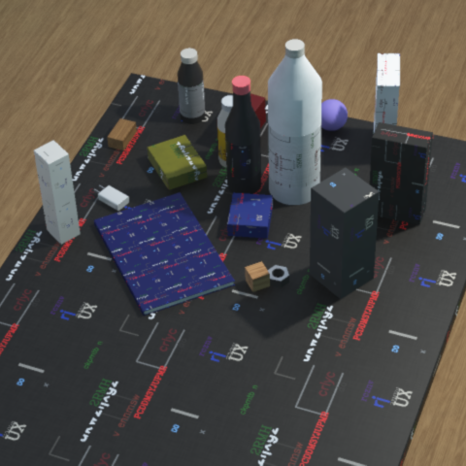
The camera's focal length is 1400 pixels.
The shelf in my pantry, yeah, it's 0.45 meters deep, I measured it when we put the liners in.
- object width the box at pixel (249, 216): 0.07 meters.
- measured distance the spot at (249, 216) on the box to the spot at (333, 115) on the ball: 0.28 meters.
